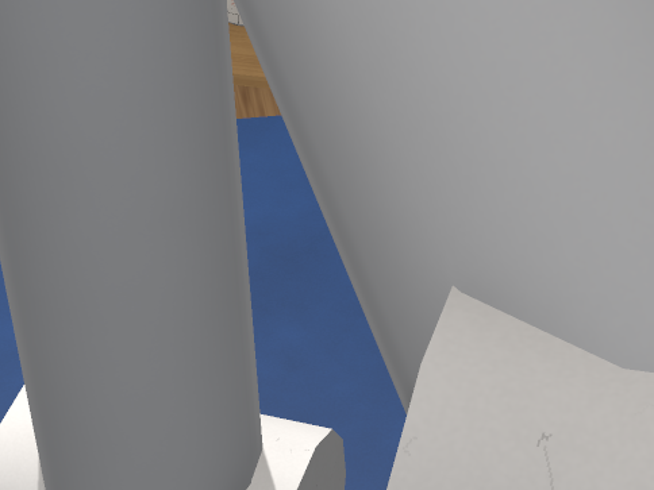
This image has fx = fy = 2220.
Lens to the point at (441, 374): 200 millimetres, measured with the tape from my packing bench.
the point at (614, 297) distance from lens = 202 millimetres
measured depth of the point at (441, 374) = 200 millimetres
